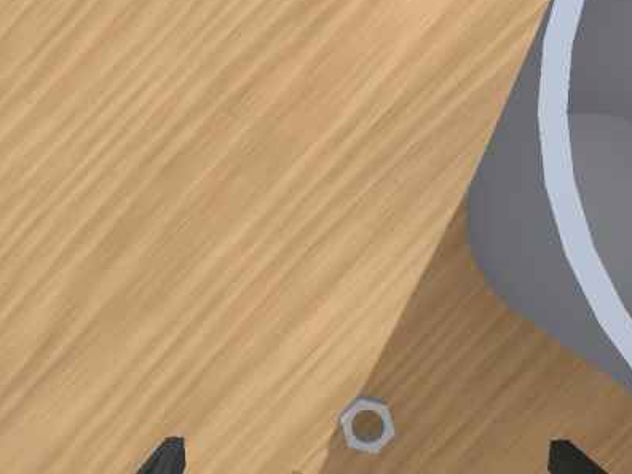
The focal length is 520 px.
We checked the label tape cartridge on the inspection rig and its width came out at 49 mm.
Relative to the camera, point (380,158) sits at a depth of 150 mm.
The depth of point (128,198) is 152 mm.
